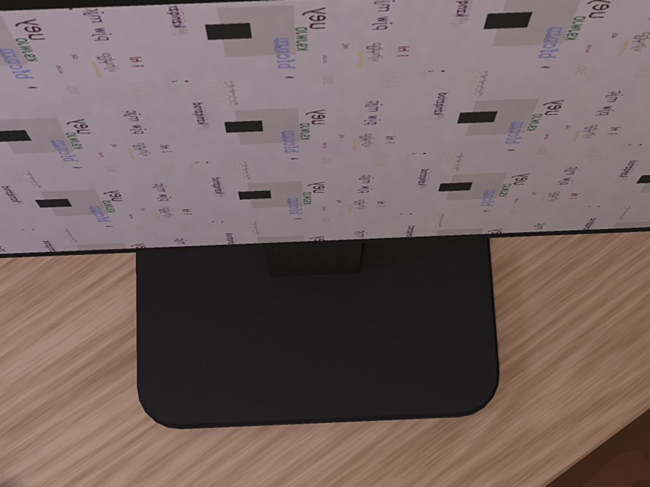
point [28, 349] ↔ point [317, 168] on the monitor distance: 12.2 in
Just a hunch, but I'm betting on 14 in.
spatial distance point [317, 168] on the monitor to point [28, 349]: 12.2 in
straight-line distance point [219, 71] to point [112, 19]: 2.3 in
